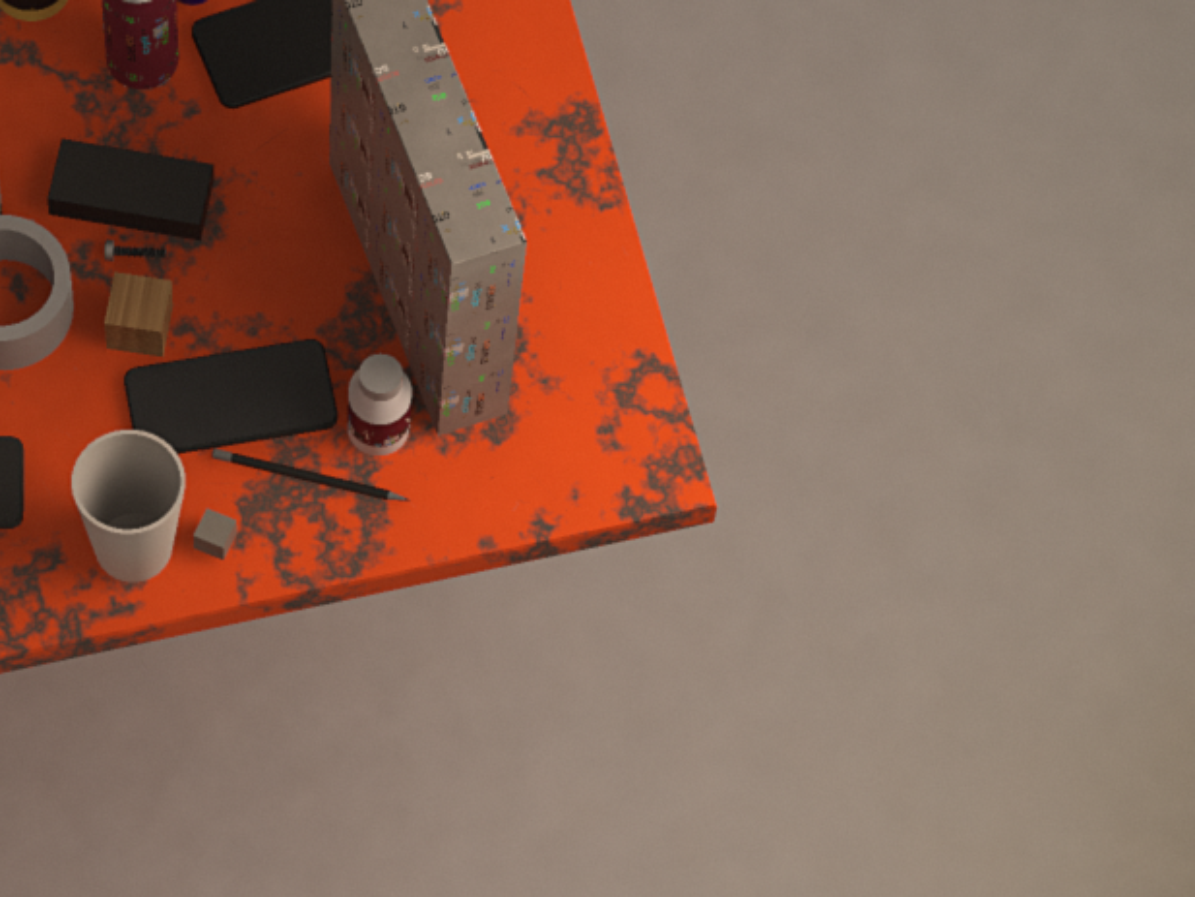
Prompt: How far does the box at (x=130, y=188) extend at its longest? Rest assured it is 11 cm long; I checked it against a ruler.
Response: 11 cm

